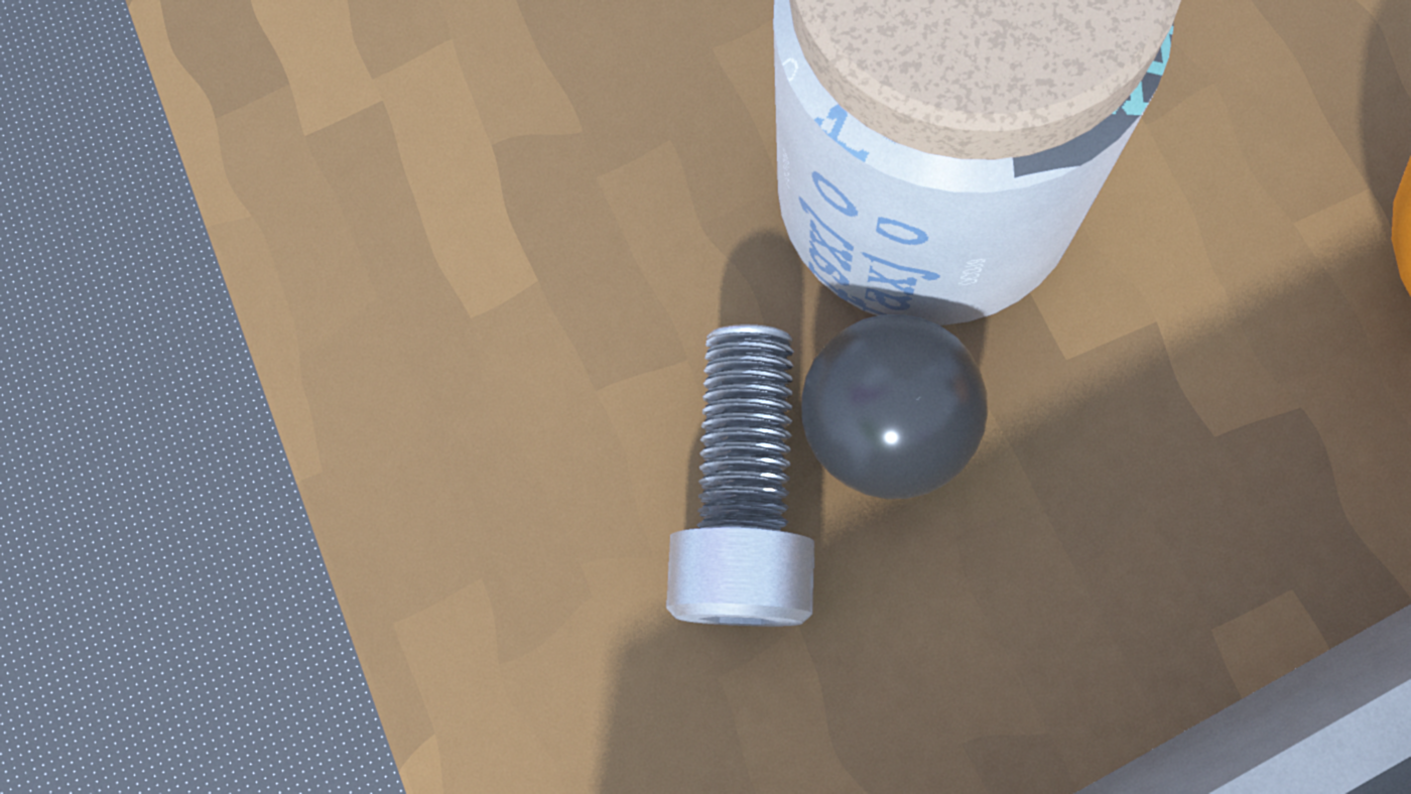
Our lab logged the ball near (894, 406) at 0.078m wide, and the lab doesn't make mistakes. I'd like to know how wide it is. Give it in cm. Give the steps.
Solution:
Real size = 7.8 cm, as given
So the width is 7.8 cm.
